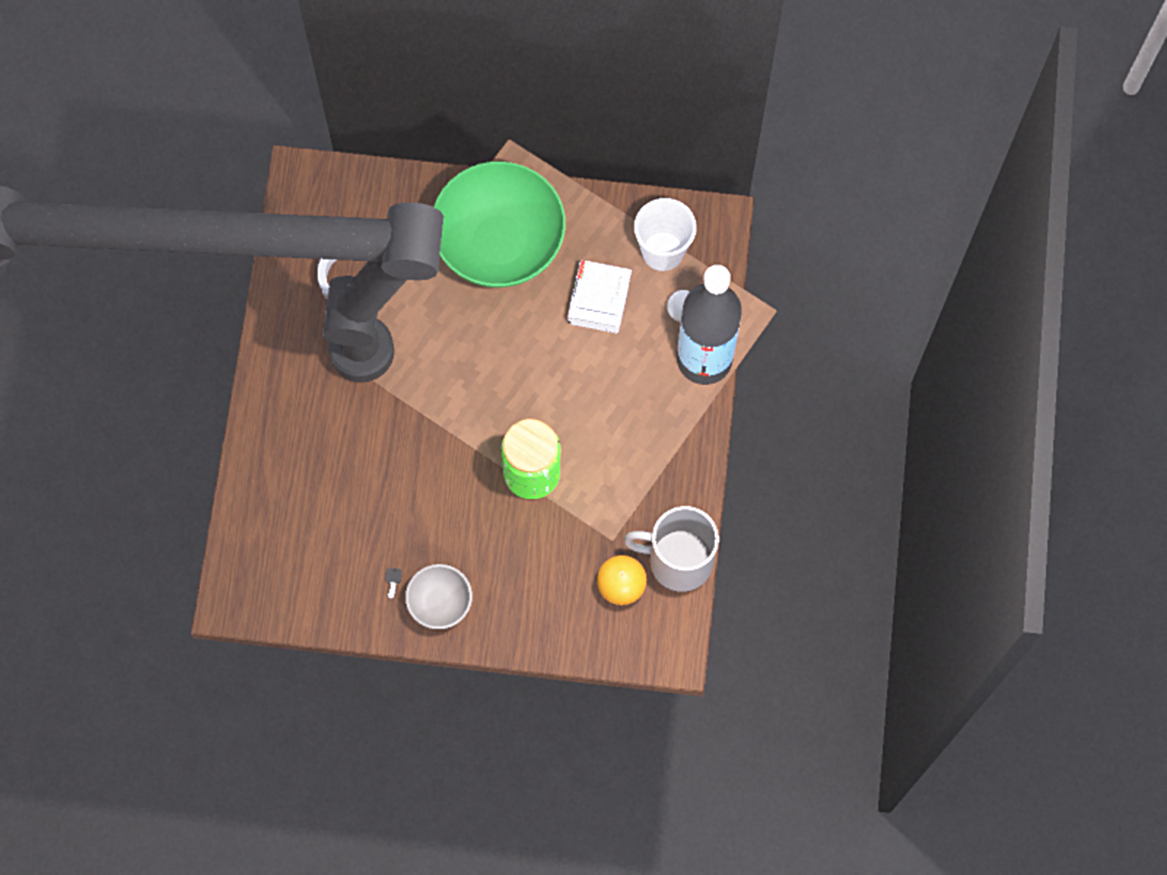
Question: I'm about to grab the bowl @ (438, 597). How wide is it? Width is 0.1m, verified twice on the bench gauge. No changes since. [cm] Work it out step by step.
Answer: Actual size ≈ 10.0 cm (your figure)
There's nothing to calculate: the width is 10.0 cm.
